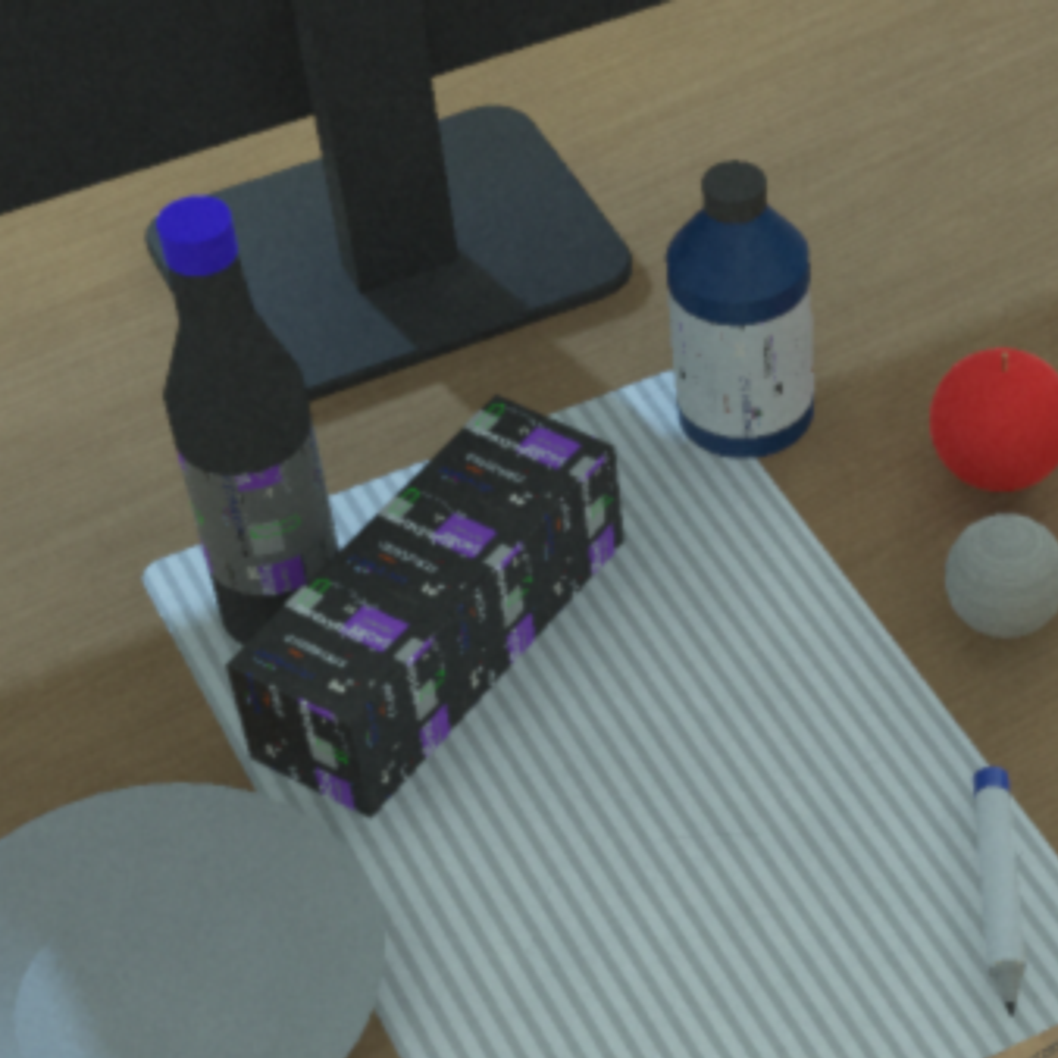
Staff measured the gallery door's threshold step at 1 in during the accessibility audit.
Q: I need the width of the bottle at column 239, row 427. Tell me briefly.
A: Probably around 2.2 in.
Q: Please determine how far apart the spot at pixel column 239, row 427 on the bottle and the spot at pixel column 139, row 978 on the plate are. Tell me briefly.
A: The distance is about 9.3 in.
